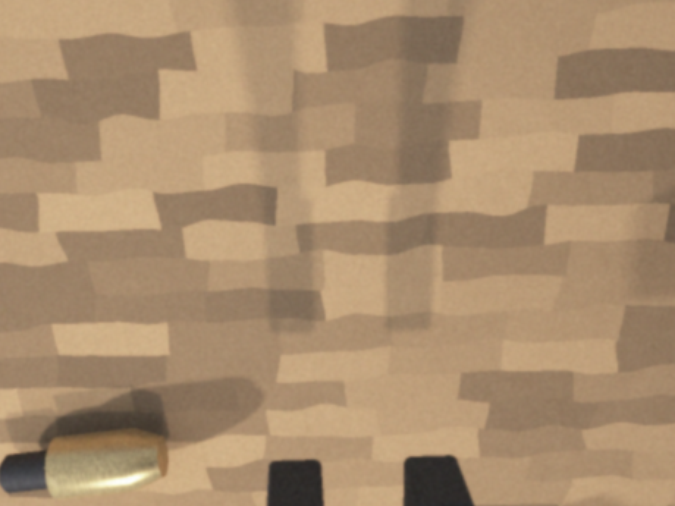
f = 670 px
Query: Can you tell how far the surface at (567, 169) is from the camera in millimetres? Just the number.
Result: 149
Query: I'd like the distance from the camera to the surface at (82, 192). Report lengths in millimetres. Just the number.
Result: 145
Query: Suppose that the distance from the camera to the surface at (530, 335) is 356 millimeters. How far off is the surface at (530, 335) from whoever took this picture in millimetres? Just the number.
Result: 356
